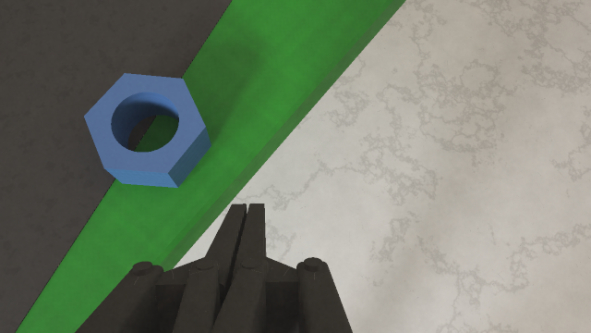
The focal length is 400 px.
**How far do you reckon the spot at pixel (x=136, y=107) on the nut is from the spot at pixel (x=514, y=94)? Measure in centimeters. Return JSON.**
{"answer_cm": 125.3}

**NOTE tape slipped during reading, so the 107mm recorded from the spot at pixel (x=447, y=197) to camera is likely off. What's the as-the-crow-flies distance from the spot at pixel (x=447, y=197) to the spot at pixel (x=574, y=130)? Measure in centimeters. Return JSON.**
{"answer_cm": 45.2}

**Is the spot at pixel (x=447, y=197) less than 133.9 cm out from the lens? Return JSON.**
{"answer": true}

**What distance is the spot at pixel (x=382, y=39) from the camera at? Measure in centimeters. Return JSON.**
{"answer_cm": 120.1}

